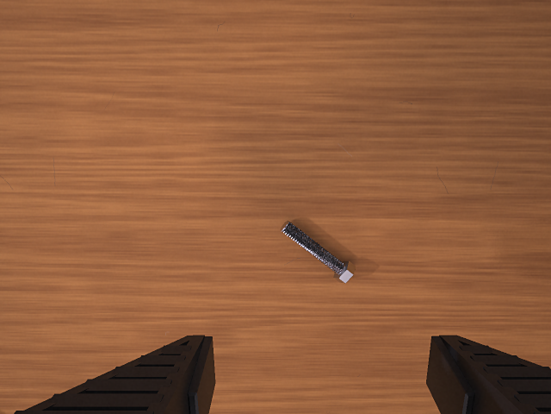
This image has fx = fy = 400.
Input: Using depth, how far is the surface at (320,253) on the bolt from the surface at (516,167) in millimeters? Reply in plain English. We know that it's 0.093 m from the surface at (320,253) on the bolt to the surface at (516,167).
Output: No need to estimate: it's 93 millimetres.
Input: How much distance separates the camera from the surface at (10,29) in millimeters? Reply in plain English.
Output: That's 157 millimetres.
